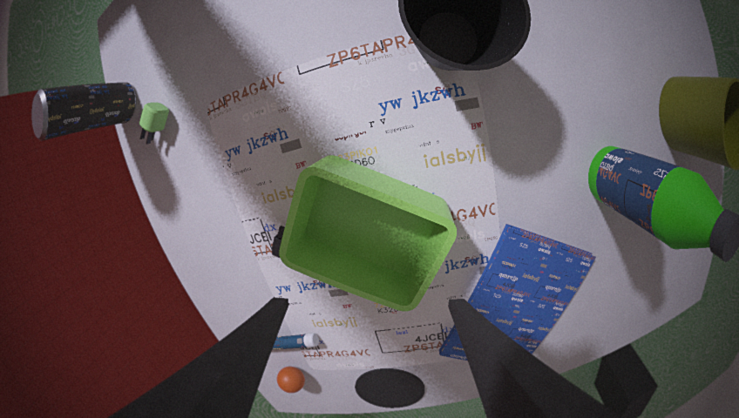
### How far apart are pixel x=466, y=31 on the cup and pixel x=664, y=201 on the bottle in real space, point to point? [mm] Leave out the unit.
198

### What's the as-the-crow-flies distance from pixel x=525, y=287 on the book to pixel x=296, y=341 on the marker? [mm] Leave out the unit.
267

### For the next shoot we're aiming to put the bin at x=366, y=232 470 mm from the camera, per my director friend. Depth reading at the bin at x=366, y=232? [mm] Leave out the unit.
268

